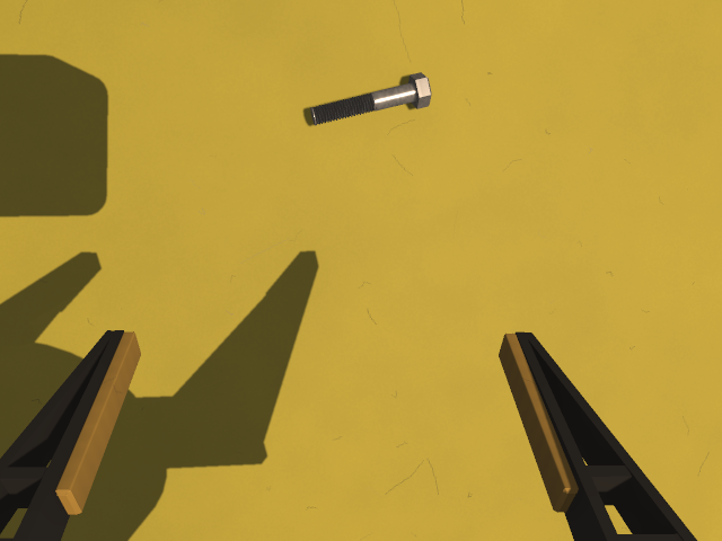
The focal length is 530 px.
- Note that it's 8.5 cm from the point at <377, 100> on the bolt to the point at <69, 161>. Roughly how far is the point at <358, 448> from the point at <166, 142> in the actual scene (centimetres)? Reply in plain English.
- 10.6 cm
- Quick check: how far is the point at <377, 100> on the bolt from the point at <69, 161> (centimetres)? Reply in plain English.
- No need to estimate: it's 8.5 cm.
